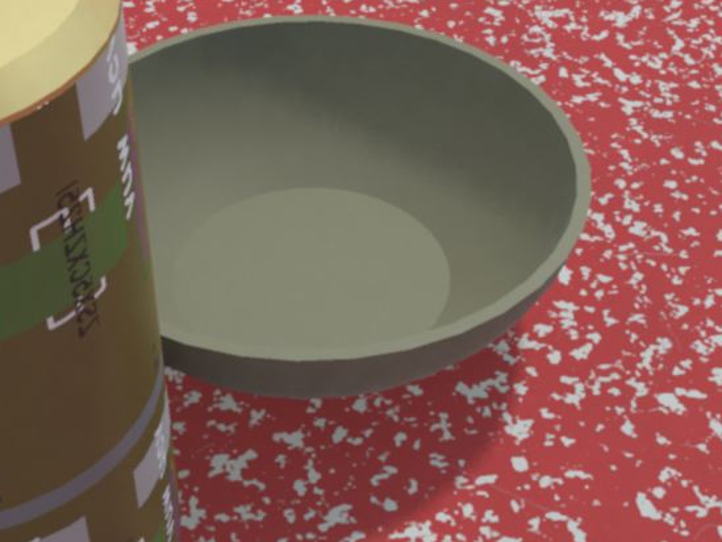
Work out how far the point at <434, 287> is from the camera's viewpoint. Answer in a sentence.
The camera is 30.7 cm from the point at <434, 287>.
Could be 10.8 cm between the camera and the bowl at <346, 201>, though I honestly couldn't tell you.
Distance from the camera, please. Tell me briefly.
Around 33 cm.
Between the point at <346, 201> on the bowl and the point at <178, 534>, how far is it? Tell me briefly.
About 10.9 cm, straight-line.
